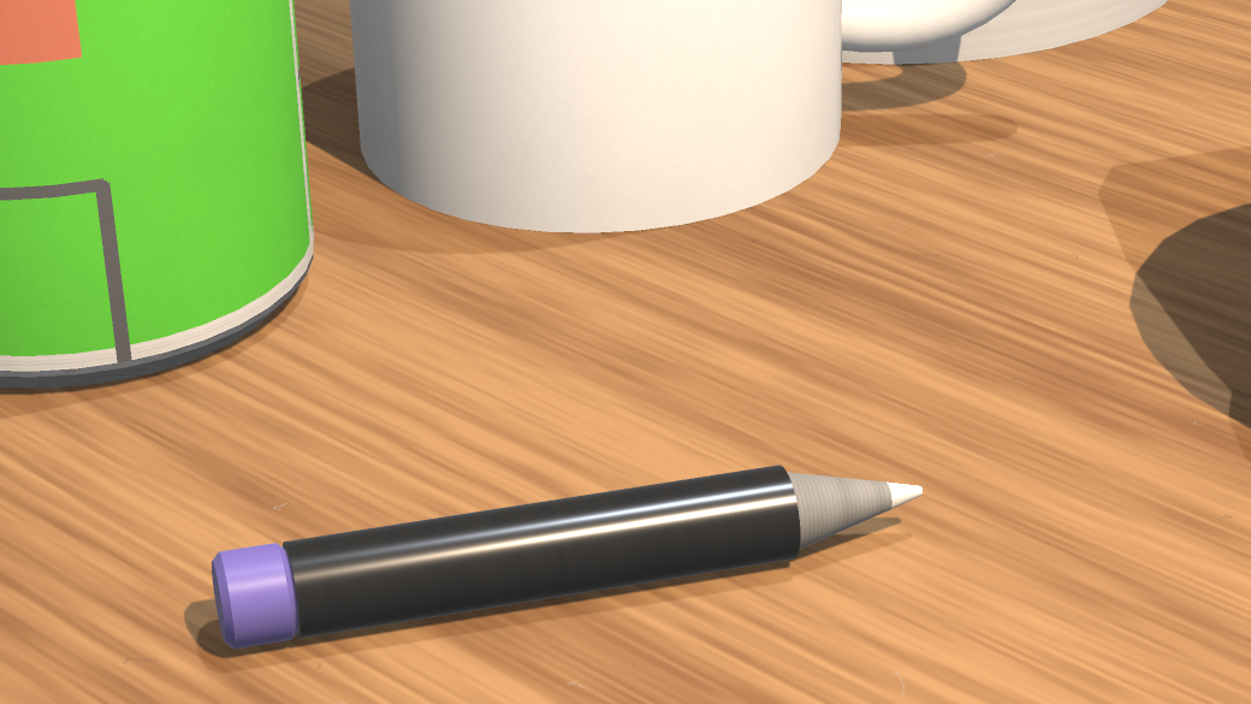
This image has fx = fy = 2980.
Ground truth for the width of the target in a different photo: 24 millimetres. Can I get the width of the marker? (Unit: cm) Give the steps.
Depth ≈ 37.6 cm
Edge pixels: (561, 499), (576, 594)
Size in pixels = √((576 - 561)² + (594 - 499)²) = 96 px
True size = depth × size in pixels / focal length = 37.6 × 96 / 2980 = 1.2 cm
